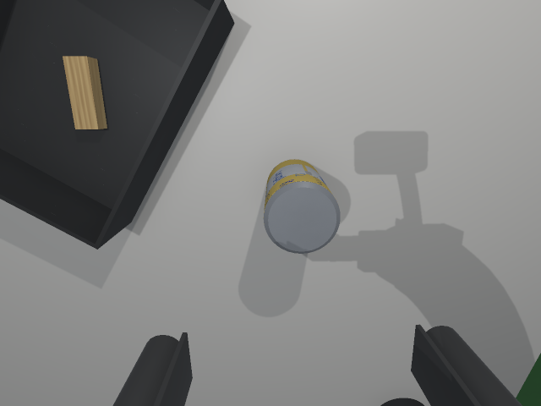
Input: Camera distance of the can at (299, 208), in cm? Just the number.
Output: 25.6
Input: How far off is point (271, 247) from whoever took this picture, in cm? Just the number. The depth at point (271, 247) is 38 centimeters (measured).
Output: 38
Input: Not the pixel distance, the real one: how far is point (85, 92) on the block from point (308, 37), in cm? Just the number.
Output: 23.2
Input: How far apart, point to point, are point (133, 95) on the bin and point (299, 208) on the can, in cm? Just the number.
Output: 22.3
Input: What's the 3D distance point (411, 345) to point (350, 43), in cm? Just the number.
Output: 39
